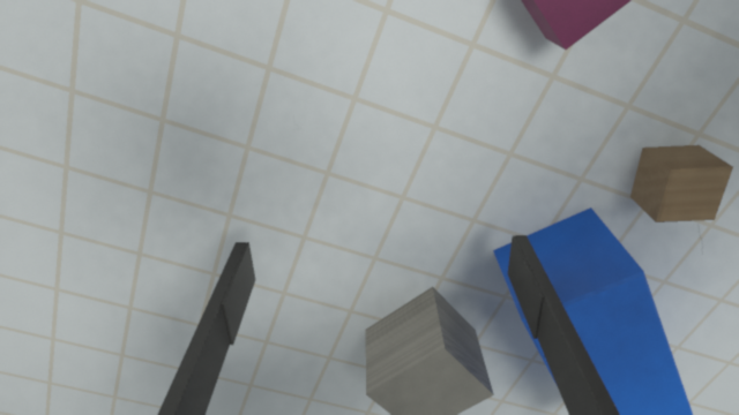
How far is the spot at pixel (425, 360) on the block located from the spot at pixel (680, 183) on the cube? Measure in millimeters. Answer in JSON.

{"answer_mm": 111}

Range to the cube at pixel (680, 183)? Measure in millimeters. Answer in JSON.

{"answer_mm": 171}

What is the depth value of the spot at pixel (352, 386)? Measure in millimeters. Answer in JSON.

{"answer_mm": 250}

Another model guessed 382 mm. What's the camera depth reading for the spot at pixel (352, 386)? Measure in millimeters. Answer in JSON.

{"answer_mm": 250}

